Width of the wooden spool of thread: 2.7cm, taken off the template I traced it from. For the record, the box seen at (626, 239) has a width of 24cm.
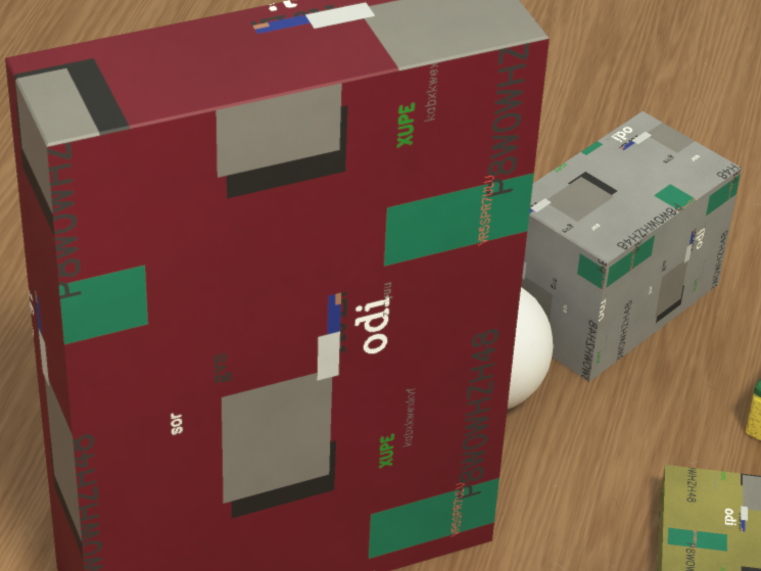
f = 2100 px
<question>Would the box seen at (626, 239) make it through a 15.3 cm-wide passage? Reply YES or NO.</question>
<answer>NO</answer>
